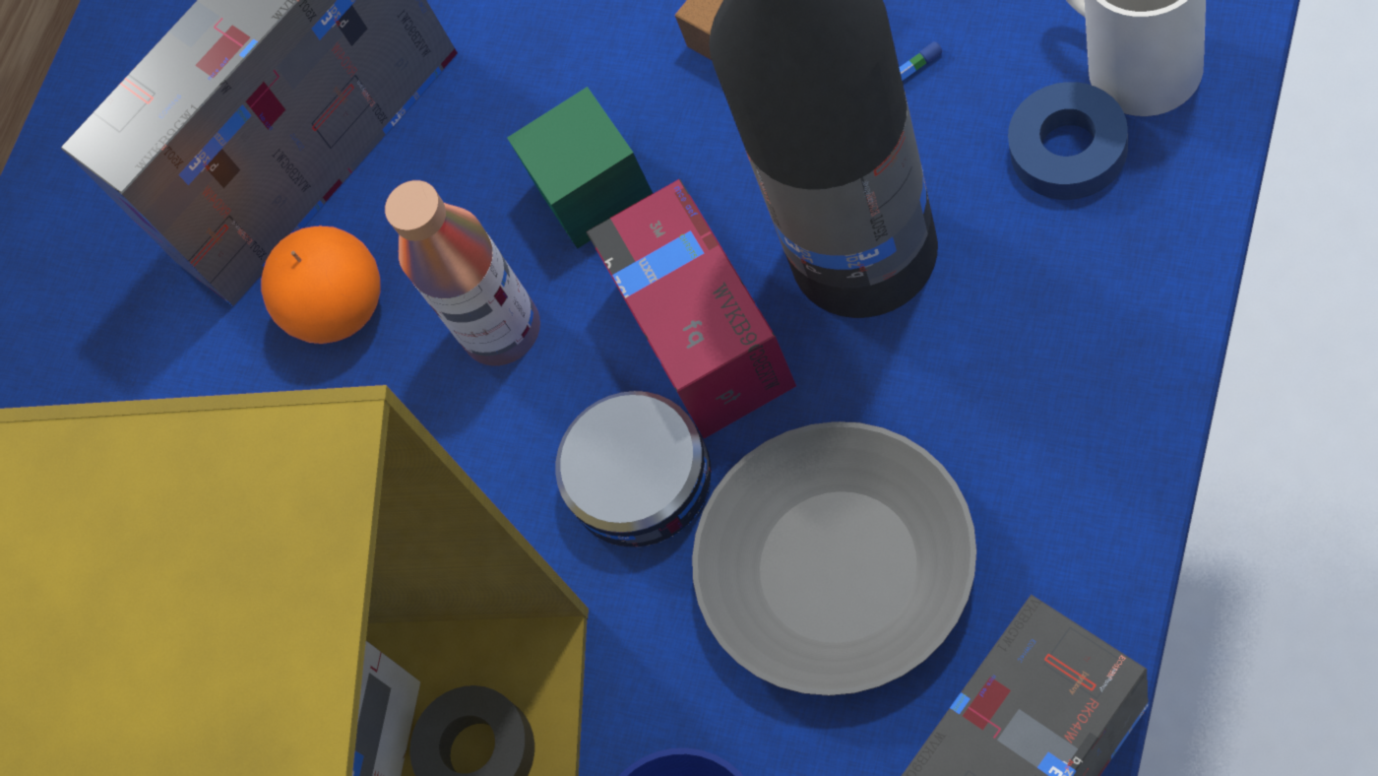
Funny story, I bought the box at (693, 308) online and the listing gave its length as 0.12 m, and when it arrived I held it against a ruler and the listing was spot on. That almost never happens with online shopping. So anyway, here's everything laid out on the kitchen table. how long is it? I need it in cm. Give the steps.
Physical size: about 12.0 cm (as stated)
So the length is 12.0 cm.
